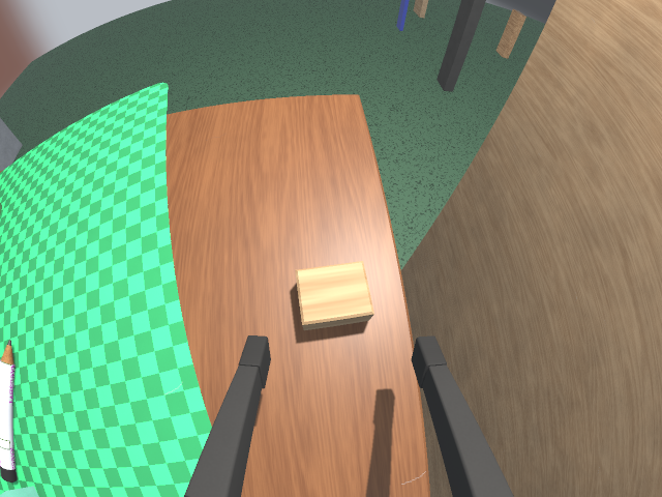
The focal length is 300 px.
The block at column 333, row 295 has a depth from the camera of 6.1 inches.
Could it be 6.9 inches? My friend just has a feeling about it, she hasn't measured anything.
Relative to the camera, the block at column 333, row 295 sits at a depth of 6.1 inches.
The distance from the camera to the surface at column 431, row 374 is 3.8 inches.
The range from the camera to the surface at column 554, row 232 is 9.3 inches.
